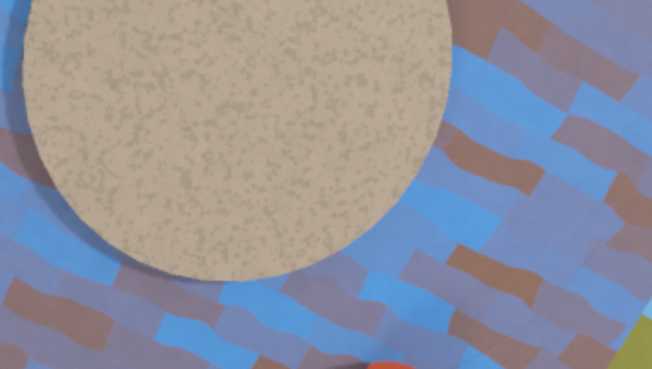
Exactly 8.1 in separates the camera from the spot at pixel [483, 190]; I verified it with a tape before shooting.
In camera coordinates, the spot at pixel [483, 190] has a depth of 8.1 in.
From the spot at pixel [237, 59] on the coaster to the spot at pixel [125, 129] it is 0.9 in.
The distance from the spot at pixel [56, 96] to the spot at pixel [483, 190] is 3.4 in.
